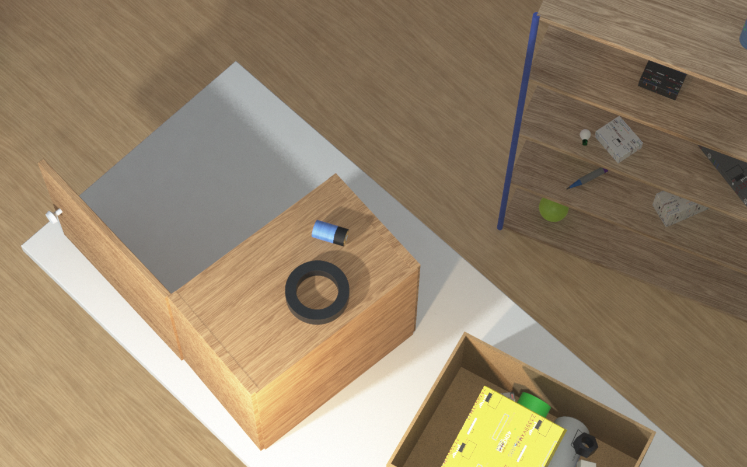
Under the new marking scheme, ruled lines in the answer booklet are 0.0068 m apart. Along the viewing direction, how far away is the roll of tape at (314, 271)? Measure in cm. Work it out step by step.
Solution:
Real span ≈ 11.5 cm
Endpoints: (285, 292), (349, 292)
Apparent span = 349 − 285 = 64 px
Focal length ≈ 1720 px
Depth = focal length × real span / apparent span = 1720 × 11.5 / 64 = 309.1 cm
